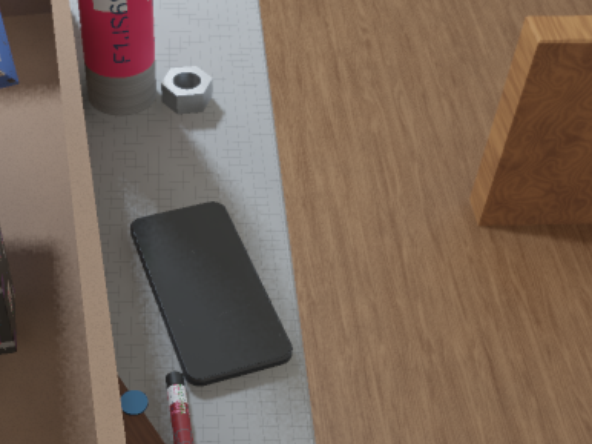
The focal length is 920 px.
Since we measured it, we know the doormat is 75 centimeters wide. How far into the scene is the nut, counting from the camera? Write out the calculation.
Real span: about 4.2 cm
Edges: (161, 89), (210, 89)
Span in pixels = 210 - 161 = 49 px
Distance from the camera = focal length * real span / span in pixels = 920 * 4.2 / 49 = 78.9 cm
